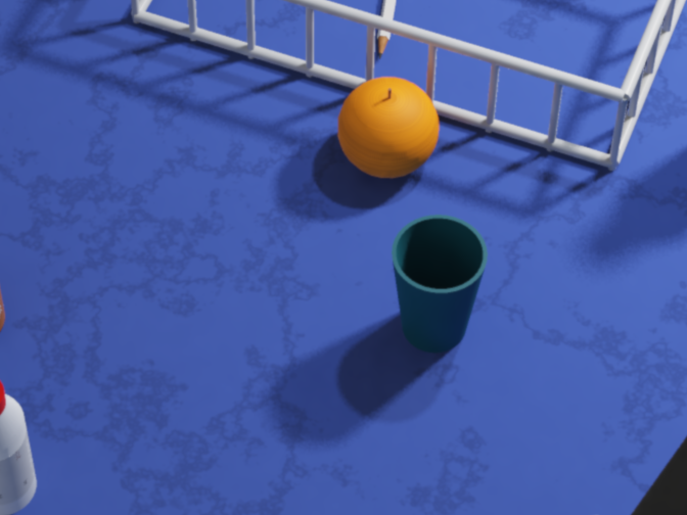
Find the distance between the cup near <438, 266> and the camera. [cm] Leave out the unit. 169.1
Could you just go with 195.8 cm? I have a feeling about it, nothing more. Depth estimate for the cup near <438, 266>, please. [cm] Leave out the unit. 169.1
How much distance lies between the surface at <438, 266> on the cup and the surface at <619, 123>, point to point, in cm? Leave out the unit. 18.3
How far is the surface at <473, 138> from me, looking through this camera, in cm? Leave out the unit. 181.1
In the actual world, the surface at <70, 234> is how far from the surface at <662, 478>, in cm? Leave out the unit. 71.7
